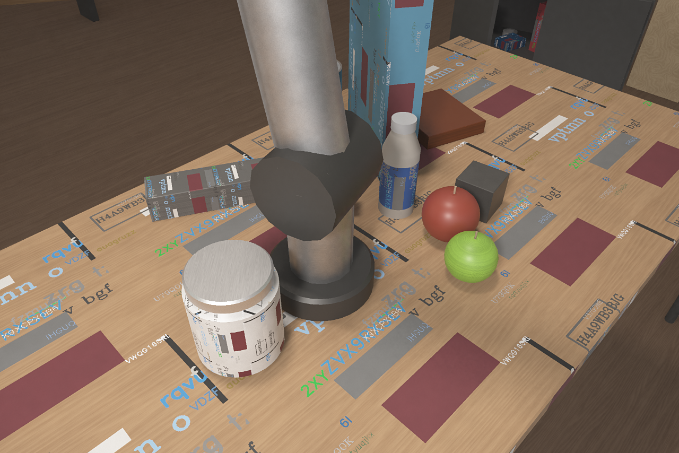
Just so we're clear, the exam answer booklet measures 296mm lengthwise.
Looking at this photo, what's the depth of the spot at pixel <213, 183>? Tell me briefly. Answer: Depth: 703mm.
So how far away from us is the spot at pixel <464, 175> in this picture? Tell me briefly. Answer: Around 697mm.
